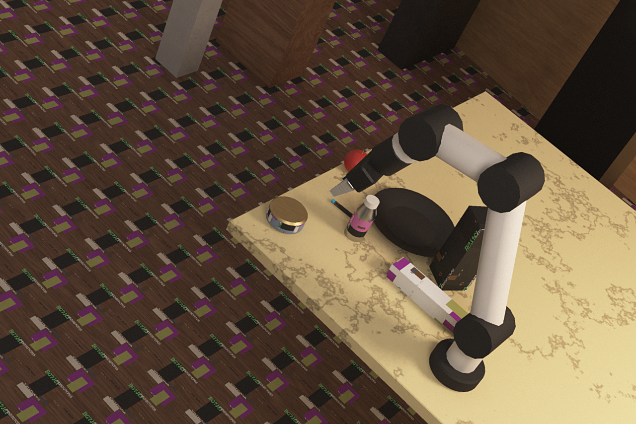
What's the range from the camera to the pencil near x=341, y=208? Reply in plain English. 2.14 m.
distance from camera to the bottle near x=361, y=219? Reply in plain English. 2.04 m, roughly.
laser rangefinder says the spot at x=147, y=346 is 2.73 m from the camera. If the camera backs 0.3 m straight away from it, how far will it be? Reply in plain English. That would be 3.03 m.
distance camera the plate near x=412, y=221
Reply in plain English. It's 2.2 m away.
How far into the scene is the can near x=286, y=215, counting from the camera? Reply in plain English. The camera is 2.02 m from the can near x=286, y=215.
